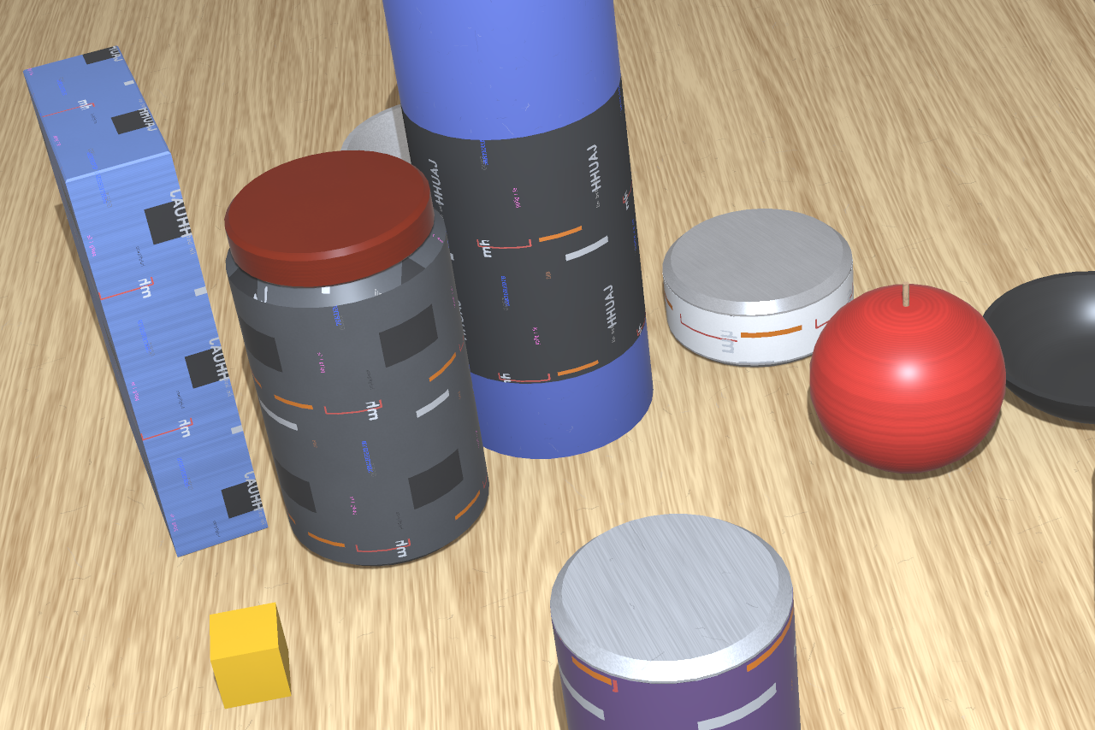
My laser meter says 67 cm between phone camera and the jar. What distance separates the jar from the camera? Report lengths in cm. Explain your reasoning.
Depth ≈ 67.0 cm (your figure)
So the depth is 67.0 cm.
